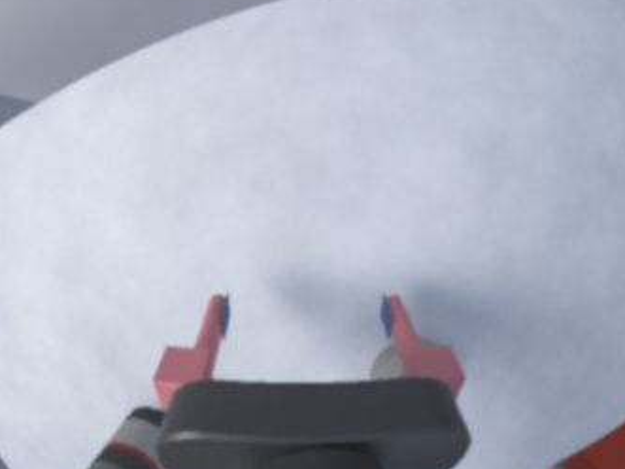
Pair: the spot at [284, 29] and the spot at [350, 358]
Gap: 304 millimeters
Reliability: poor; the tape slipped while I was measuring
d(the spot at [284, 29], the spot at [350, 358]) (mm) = 243
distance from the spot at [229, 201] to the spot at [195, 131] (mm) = 55
